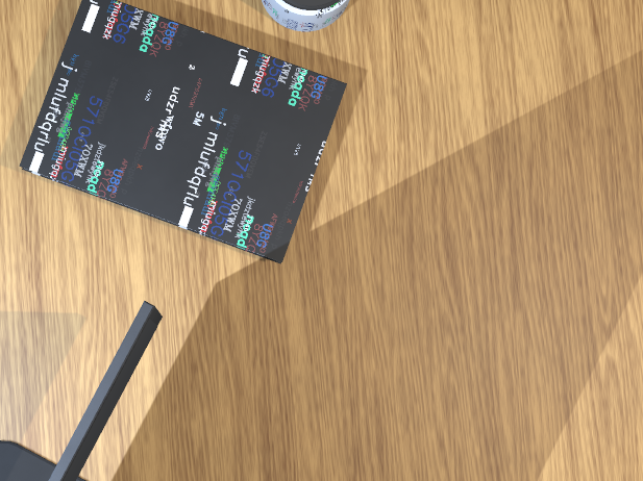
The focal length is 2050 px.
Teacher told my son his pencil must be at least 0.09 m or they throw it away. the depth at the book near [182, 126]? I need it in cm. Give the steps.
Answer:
Physical size ≈ 24.6 cm
Edges: (53, 79), (314, 174)
Size in the image = √((314 − 53)² + (174 − 79)²) = 278 px
Depth = focal length × physical size ÷ size in the image = 2050 × 24.6 ÷ 278 = 181.4 cm
